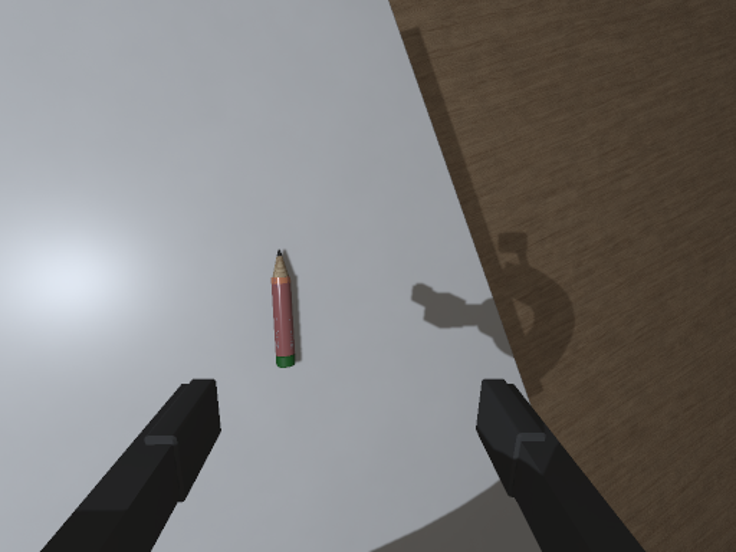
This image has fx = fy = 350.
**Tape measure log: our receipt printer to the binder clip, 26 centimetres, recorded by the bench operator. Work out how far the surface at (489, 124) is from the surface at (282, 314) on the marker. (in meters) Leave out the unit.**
1.209

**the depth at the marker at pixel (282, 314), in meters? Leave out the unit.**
0.292

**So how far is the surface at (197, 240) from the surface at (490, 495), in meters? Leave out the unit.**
0.387

